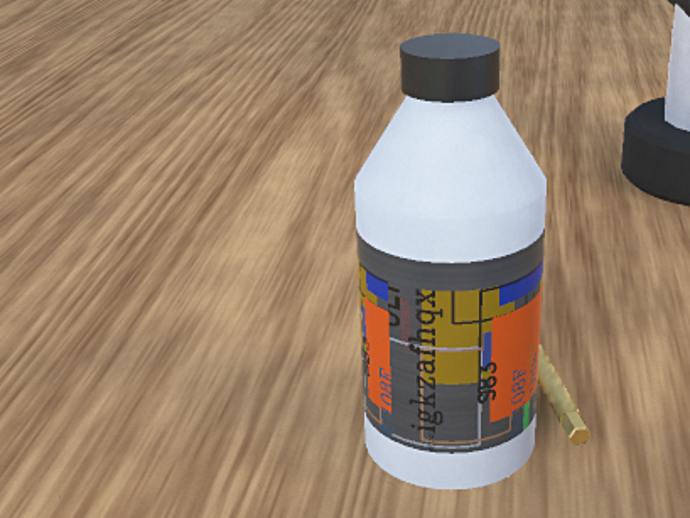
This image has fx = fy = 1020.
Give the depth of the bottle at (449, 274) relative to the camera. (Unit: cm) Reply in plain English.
The z-distance from the camera to the bottle at (449, 274) is 30.6cm.
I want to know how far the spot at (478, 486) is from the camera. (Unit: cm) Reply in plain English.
Measured from the camera, the spot at (478, 486) is 34.2cm away.
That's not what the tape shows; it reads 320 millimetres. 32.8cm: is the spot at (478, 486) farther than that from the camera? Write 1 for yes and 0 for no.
0
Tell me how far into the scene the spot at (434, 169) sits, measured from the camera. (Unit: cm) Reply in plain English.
The spot at (434, 169) sits 28.1cm from the camera.
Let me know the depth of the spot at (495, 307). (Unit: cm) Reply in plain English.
The camera depth at the spot at (495, 307) is 29.3cm.
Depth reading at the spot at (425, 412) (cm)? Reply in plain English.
The camera sees the spot at (425, 412) at a depth of 30.9cm.
